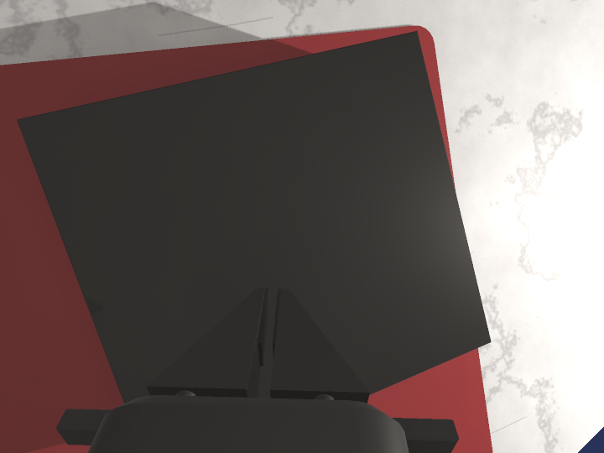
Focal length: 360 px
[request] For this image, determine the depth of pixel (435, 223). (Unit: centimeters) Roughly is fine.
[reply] 19 cm
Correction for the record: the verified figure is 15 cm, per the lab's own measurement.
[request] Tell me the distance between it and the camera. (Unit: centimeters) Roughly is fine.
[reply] 15 cm
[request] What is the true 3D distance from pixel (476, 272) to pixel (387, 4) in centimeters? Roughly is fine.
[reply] 16 cm
